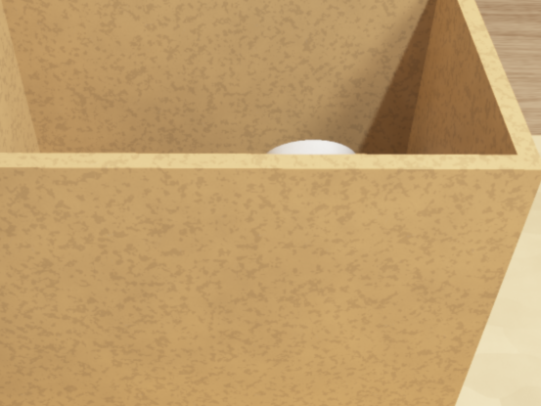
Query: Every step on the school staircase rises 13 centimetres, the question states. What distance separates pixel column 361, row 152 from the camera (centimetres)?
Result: 57.2
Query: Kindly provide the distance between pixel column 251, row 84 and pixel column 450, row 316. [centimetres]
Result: 21.9
